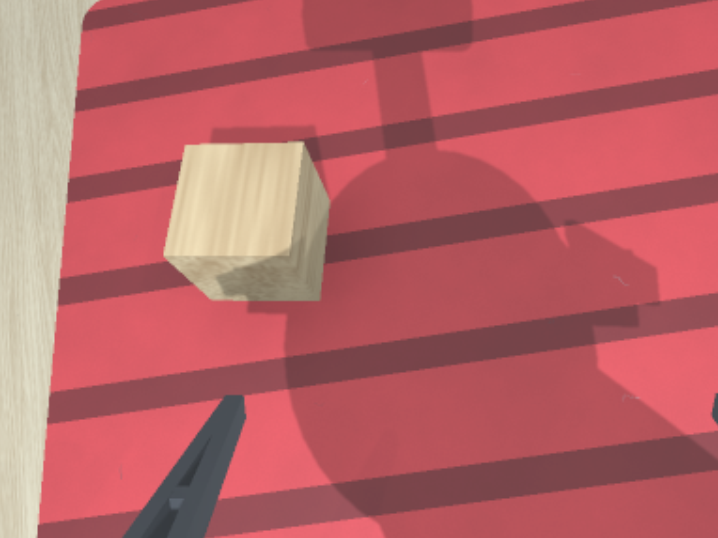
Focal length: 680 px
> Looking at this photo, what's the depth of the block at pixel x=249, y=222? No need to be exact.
approx. 23 centimeters
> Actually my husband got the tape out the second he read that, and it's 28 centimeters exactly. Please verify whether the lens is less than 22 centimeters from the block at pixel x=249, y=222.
no
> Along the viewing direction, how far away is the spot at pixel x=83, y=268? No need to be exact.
approx. 35 centimeters
